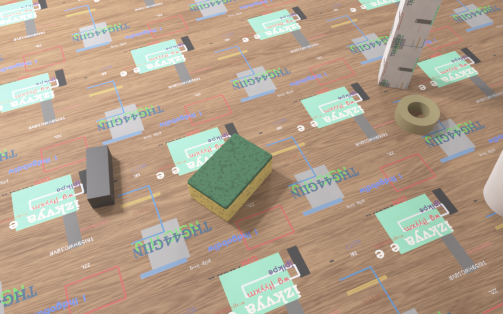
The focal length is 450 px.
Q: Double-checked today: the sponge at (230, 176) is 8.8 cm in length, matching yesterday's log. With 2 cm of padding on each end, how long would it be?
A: 12.8 cm
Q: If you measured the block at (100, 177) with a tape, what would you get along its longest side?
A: 7.2 cm
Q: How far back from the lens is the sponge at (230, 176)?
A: 47.3 cm
